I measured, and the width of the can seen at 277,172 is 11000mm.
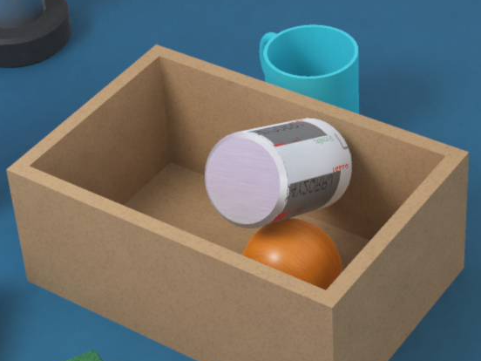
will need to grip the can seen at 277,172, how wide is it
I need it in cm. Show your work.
11000mm can't be right, so I'll go by the picture.
Depth ~ 117.2 cm
Edges: (268, 125), (288, 218)
Span in pixels = sqrt((288 - 268)**2 + (218 - 125)**2) = 95 px
Focal length ~ 1540 px
Actual span = depth * span in pixels / focal length = 117.2 * 95 / 1540 = 7.2 cm
